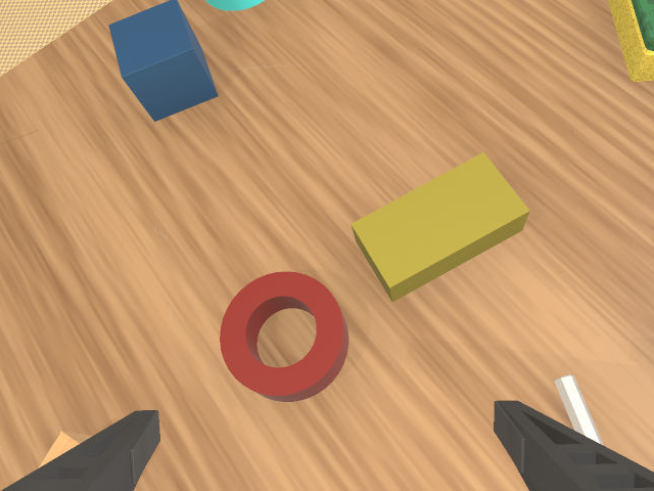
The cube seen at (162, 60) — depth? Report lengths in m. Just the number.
0.293

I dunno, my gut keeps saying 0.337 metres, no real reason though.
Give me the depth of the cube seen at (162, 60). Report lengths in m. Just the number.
0.293

